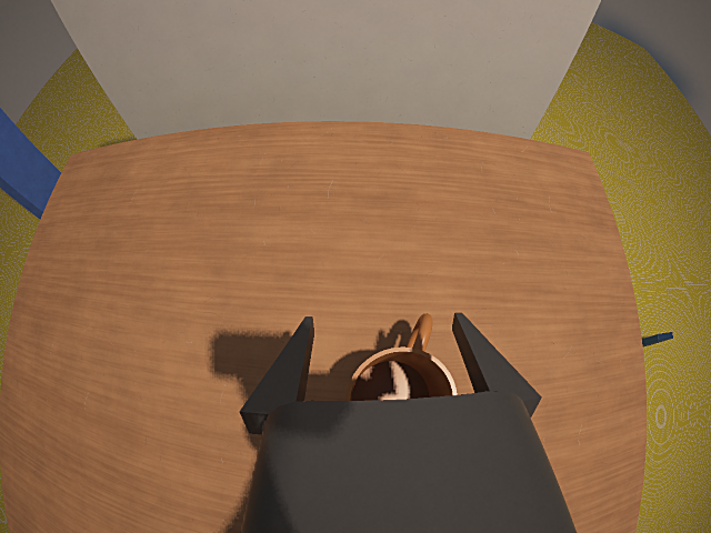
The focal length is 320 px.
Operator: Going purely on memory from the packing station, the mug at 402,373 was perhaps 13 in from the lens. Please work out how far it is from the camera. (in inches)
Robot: 11.1 in
